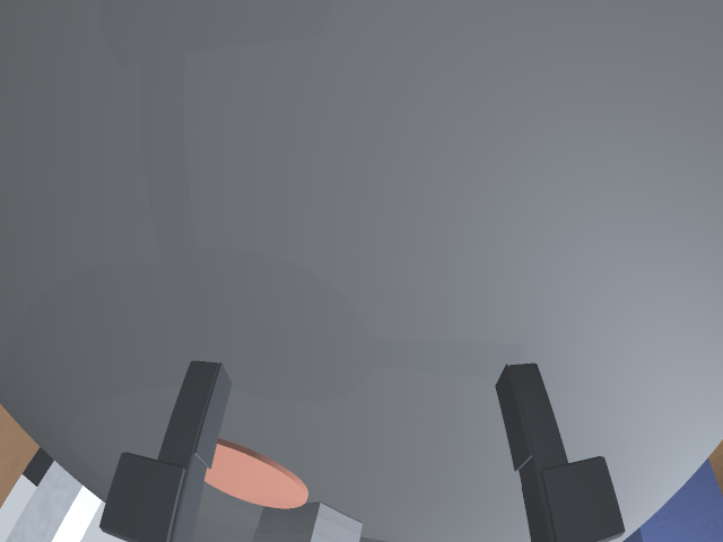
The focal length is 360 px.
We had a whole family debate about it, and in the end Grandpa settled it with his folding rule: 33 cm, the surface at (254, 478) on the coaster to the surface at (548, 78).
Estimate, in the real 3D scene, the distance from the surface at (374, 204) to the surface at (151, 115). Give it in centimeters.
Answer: 9.7
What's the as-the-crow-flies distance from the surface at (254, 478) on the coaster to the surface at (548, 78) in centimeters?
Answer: 33
